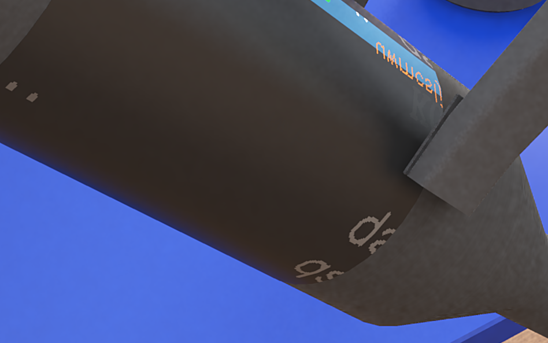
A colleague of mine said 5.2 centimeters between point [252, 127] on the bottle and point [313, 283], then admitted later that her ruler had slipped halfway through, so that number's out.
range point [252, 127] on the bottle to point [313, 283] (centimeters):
6.4
